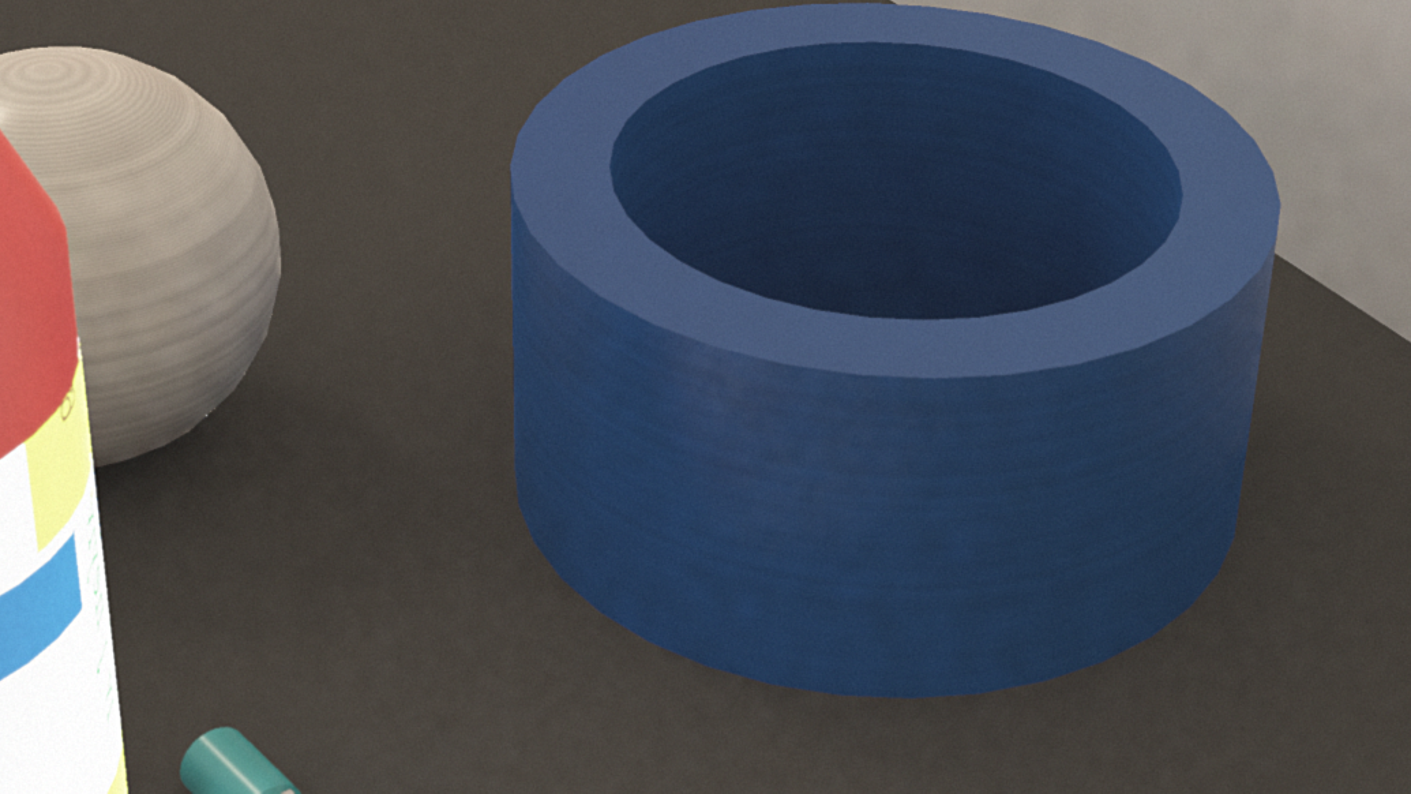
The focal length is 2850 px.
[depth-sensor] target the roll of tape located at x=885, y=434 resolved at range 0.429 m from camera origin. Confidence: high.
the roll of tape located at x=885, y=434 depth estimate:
0.429 m.
